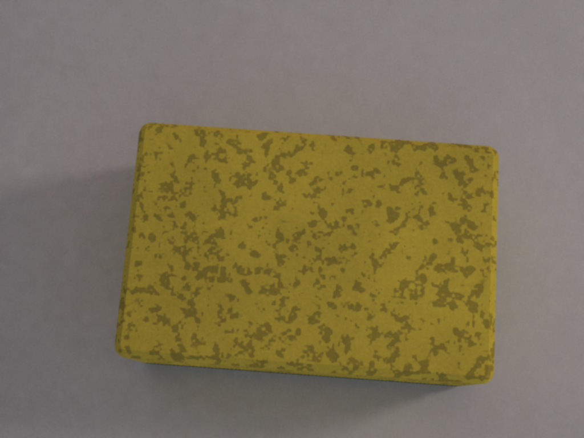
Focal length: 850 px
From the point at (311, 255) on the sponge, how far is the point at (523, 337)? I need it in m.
0.081
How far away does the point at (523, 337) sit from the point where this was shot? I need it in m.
0.269
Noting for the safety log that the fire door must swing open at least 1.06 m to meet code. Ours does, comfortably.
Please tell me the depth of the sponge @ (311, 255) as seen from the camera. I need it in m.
0.235
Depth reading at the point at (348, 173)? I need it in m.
0.24
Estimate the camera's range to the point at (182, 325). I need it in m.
0.231
